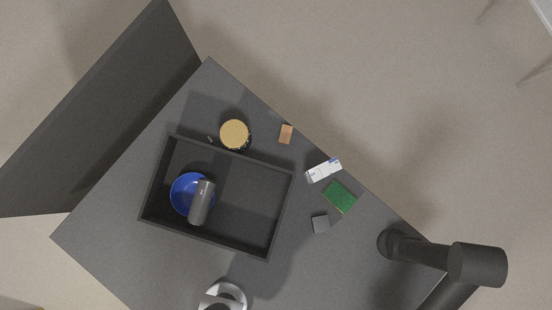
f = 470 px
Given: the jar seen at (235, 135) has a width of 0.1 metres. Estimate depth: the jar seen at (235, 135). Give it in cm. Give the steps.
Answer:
True span ≈ 10.0 cm (given)
Endpoints: (223, 123), (248, 148)
Span in pixels = √((248 − 223)² + (148 − 123)²) = 35 px
Depth = focal length × true span / span in pixels = 470 × 10.0 / 35 = 134.3 cm
